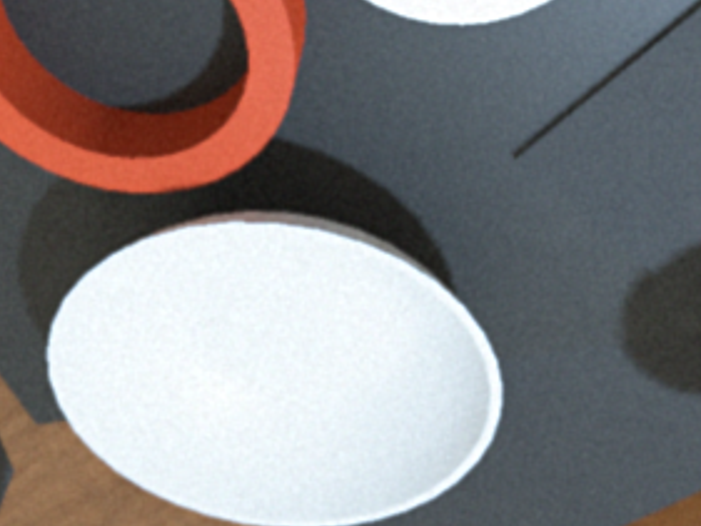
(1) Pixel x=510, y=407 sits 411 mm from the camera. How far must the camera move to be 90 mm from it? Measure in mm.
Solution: 321
